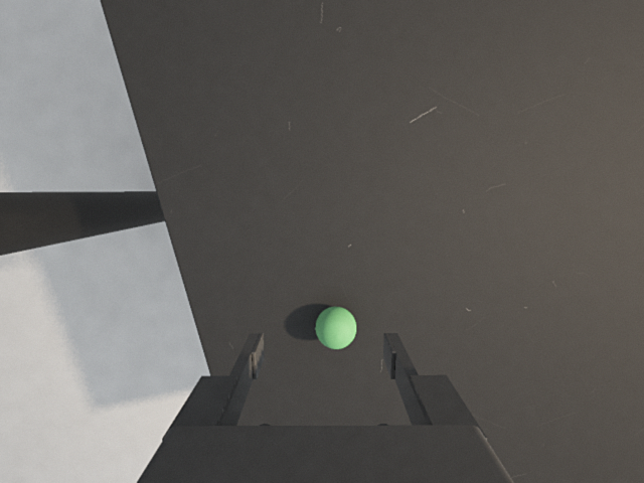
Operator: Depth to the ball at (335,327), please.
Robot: The ball at (335,327) sits about 27.8 cm away.
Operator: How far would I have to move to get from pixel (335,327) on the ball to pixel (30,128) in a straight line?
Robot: My estimate is 120.1 cm.
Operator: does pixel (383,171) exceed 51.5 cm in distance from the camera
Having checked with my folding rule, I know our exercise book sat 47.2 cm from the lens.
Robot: no
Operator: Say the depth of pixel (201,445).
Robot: Maybe 7.1 cm.
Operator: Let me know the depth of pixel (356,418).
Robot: Roughly 34.3 cm.
